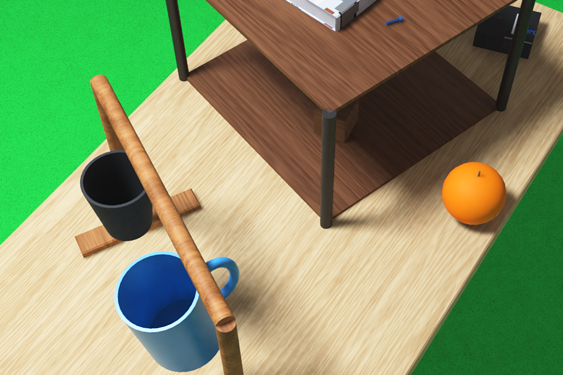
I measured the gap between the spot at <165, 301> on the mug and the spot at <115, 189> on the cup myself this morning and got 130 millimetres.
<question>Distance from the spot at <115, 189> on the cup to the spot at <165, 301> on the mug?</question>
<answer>130 millimetres</answer>
